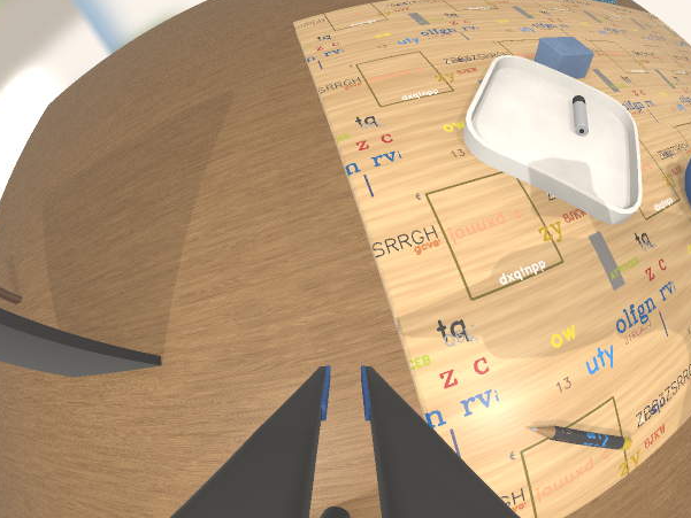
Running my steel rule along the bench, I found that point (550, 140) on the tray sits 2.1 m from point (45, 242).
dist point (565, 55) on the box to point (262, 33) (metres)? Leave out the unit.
1.909
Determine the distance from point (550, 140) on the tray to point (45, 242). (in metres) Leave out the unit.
2.1
